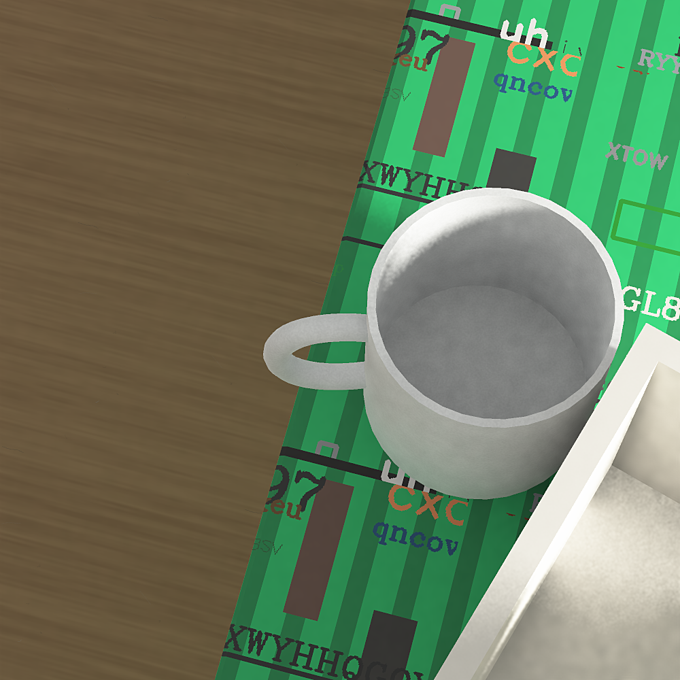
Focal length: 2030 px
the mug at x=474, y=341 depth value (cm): 78
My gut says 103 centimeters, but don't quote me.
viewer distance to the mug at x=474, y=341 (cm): 78
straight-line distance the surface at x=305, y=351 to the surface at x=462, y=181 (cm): 69
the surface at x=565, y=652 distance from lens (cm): 74
